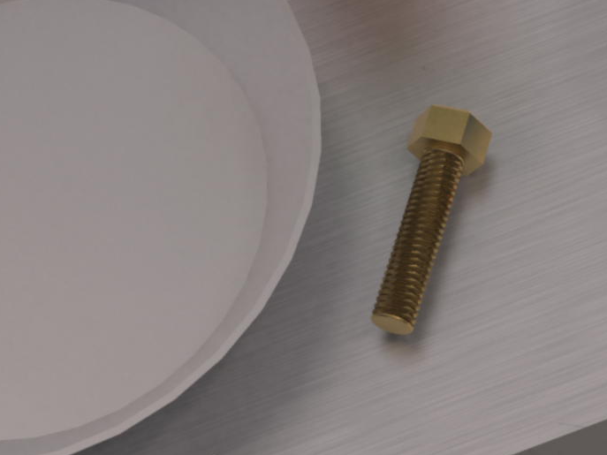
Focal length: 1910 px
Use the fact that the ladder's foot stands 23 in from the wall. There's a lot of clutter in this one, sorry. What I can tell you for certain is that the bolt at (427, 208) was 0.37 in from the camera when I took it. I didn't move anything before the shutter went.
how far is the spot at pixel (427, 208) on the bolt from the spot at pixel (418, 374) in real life 2.3 in
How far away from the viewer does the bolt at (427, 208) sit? That 0.37 in doesn't fit this picture. I'd estimate 26.5 in.
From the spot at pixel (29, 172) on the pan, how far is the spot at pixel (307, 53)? 4.8 in
